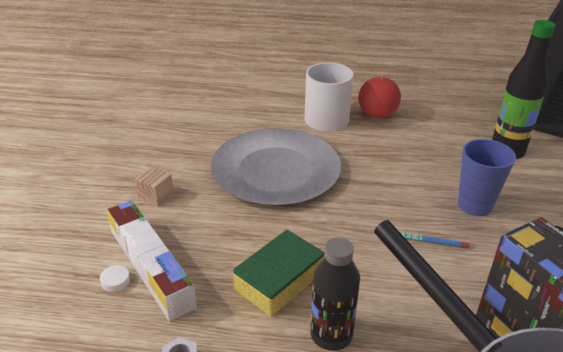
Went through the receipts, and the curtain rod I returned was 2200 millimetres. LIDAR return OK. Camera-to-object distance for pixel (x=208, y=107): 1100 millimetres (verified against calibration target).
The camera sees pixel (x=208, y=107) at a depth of 1100 millimetres.
